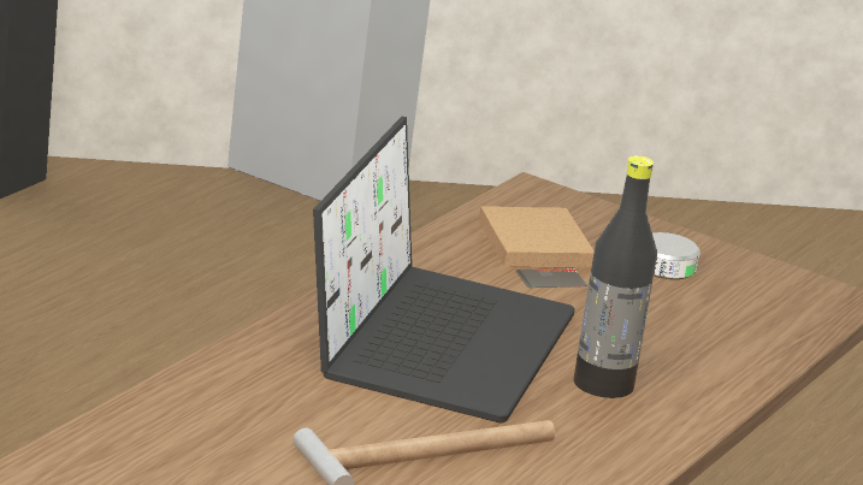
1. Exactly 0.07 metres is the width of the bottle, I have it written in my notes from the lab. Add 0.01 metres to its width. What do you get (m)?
That would be 0.08 metres.
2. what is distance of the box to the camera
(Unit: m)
The depth is 3.43 metres.
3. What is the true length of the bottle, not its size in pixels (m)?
0.3 metres end to end.
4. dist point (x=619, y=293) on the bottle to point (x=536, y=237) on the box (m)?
0.42 metres
